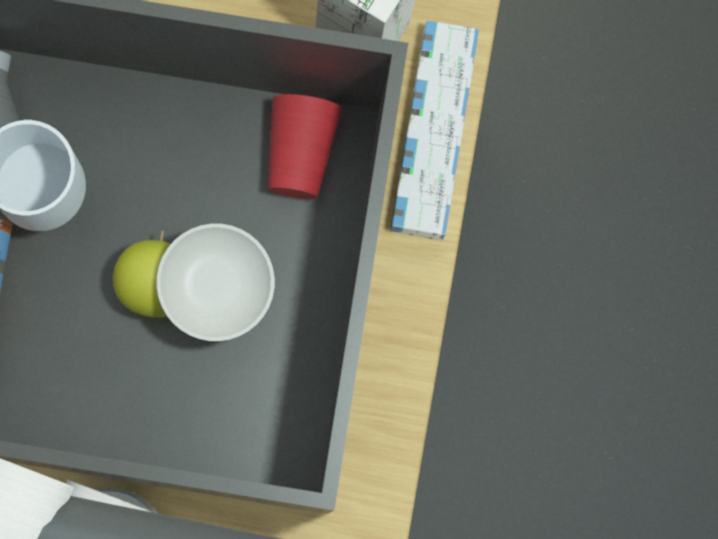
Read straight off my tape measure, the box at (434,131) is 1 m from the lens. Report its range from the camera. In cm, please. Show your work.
Distance = 100.0 cm, as given
Answer: 100.0 cm
